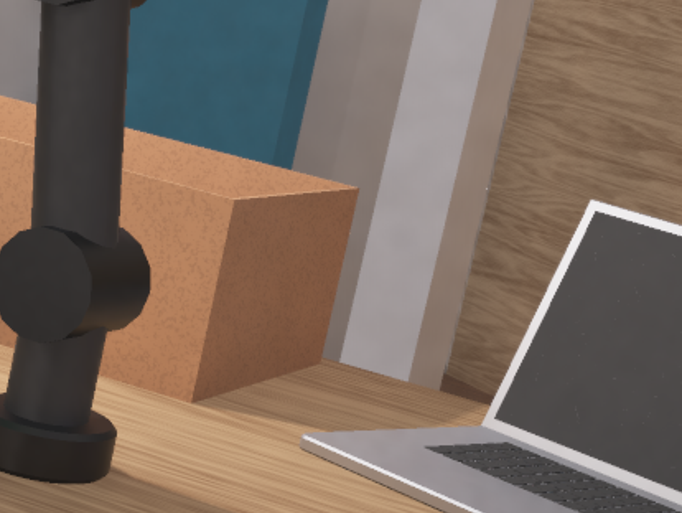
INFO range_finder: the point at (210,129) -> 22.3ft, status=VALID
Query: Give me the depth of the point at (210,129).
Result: 22.3ft
